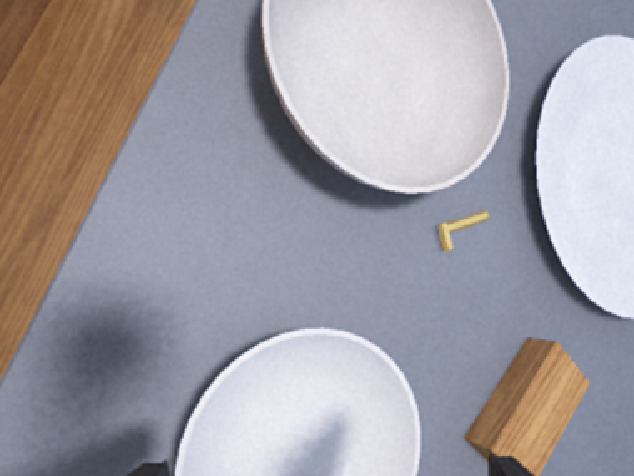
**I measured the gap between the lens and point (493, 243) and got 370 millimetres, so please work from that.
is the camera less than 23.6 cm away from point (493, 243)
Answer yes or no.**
No.

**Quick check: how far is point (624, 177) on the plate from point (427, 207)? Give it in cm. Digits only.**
24.2

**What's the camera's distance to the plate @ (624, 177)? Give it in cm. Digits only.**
43.6

